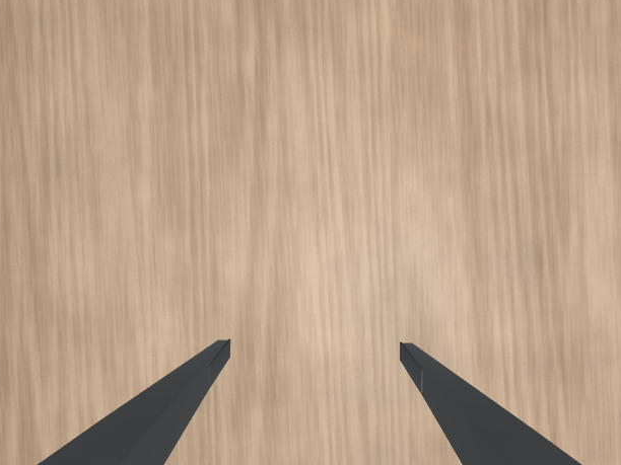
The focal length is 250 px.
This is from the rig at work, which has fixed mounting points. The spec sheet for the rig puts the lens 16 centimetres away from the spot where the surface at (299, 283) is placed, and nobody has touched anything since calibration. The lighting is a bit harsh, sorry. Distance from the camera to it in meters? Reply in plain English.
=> The depth is 0.16 meters.
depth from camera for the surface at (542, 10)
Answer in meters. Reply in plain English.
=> Depth: 0.152 meters.
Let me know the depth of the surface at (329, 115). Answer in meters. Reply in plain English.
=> 0.157 meters from the camera.
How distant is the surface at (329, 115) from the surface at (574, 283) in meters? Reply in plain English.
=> I get 0.183 meters.
